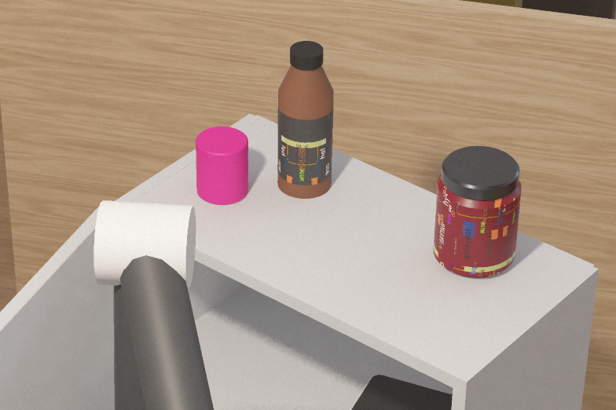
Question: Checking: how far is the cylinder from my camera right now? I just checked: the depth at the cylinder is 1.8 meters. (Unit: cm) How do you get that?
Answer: Depth ≈ 180.0 cm (your figure)
So the depth is 180.0 cm.
